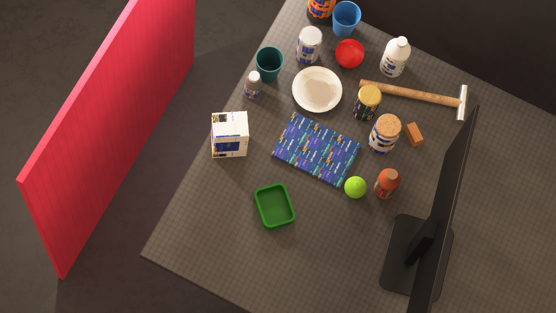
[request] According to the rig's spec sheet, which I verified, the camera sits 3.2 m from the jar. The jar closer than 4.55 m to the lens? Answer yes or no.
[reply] yes
